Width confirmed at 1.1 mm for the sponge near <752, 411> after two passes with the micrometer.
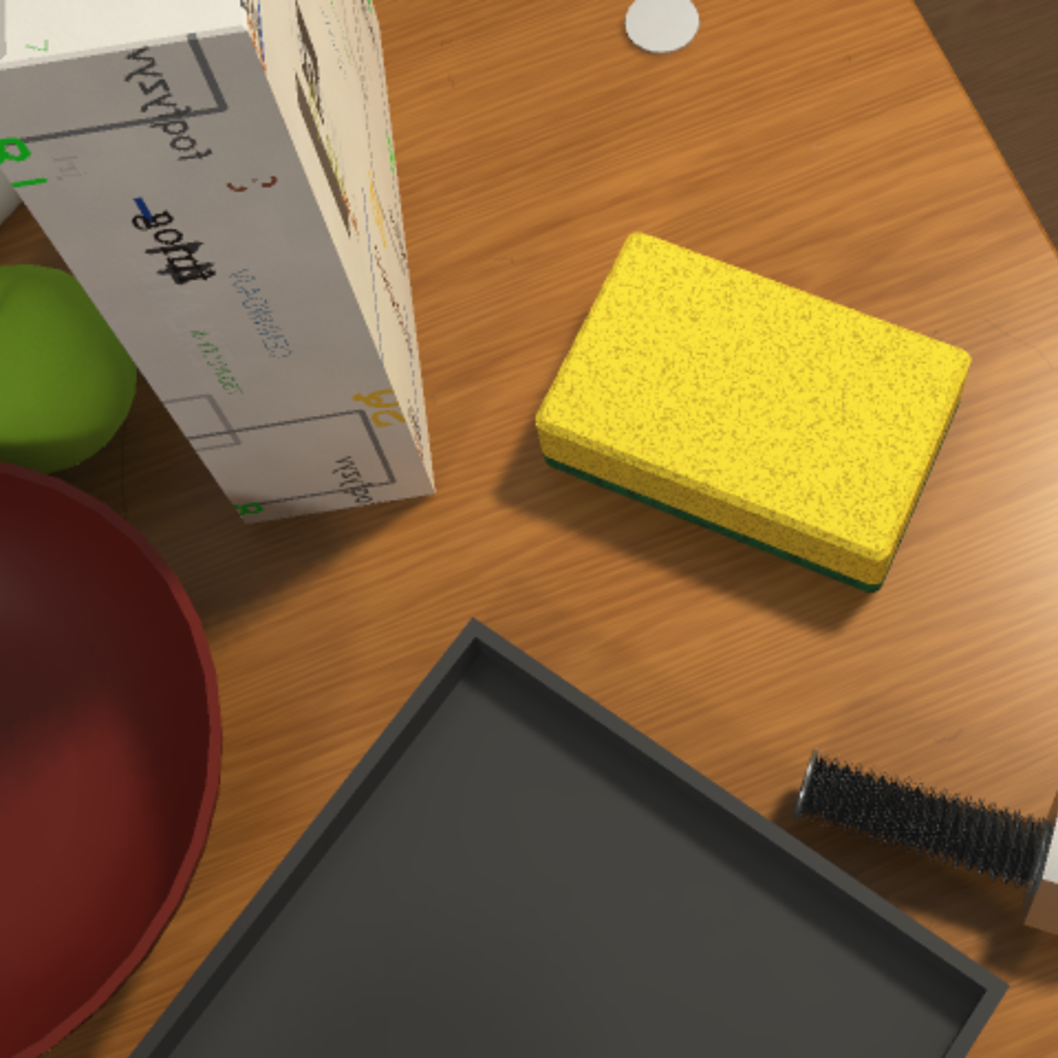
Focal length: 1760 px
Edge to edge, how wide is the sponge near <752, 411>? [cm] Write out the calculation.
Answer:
1.1 mm can't be right, so I'll go by the picture.
Depth ~ 49.7 cm
Opposite edges: (702, 524), (795, 289)
Size in the image = sqrt((795 - 702)**2 + (524 - 289)**2) = 253 px
Real size = depth * size in the image / focal length = 49.7 * 253 / 1760 = 7.1 cm
